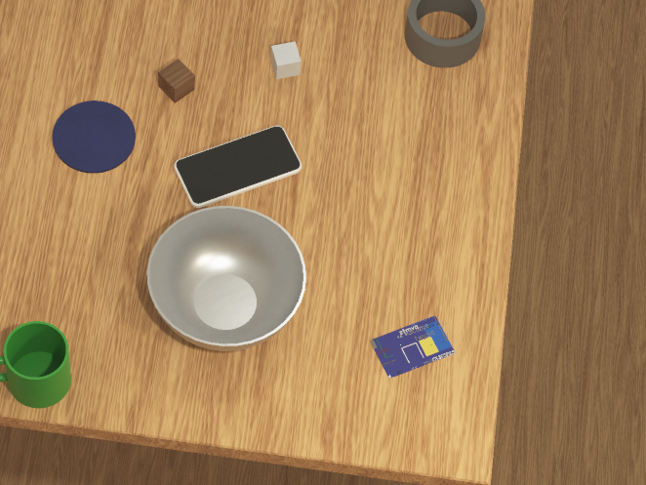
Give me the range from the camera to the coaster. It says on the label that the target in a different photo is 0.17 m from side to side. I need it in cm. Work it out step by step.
Physical span ≈ 10.1 cm
Opposite edges: (53, 137), (135, 137)
Span in pixels = 135 - 53 = 82 px
Focal length ≈ 2270 px
Distance from the camera = focal length · physical span / span in pixels = 2270 · 10.1 / 82 = 279.6 cm
